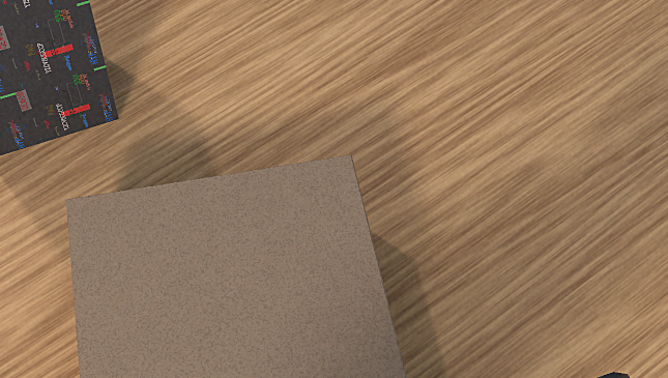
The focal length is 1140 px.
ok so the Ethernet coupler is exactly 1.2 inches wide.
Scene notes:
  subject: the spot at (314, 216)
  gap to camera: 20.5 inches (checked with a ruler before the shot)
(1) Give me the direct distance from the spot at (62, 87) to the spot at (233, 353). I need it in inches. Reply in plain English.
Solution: Straight line: 7.2 inches.
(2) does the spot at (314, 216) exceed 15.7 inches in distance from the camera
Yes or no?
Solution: yes
